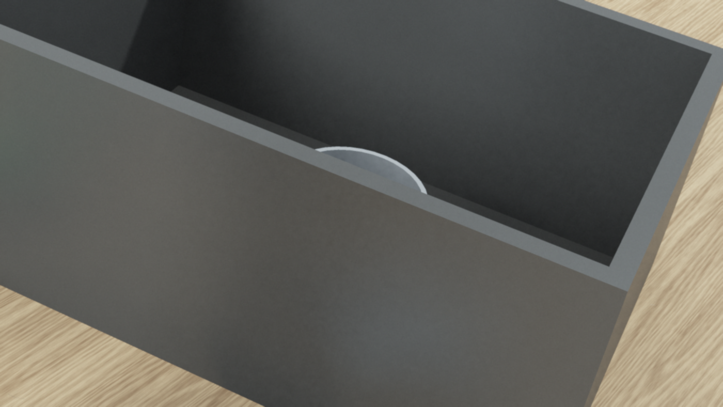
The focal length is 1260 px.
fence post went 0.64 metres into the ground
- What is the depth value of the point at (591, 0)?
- 1.17 metres.
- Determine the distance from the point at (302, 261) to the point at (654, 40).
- 0.28 metres.
